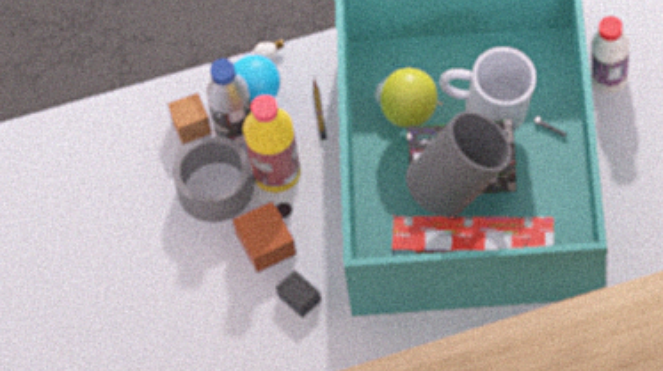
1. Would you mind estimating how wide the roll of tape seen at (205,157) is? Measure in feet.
0.3 feet
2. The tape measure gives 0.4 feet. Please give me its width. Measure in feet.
0.4 feet
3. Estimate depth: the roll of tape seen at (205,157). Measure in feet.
13.5 feet
